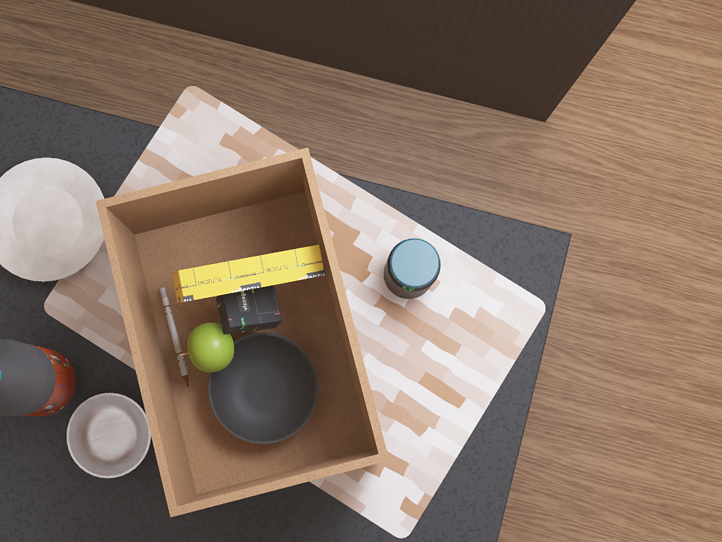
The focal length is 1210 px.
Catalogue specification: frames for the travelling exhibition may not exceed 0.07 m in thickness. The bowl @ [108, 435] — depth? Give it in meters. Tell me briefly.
I'd estimate 1.6 m.
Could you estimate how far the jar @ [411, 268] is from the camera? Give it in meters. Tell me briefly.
Its depth is about 1.52 m.
